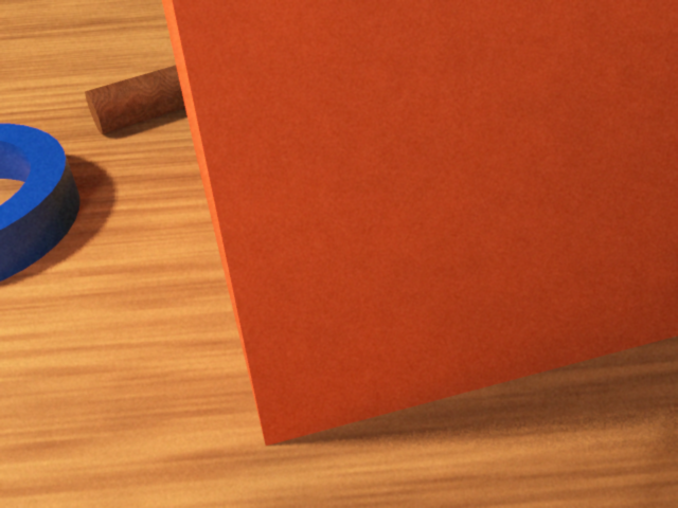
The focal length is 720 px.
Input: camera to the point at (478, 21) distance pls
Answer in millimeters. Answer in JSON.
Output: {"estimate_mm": 166}
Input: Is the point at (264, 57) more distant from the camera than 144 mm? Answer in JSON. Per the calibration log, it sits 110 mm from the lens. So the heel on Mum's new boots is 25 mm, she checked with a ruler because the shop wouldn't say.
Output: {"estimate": false}
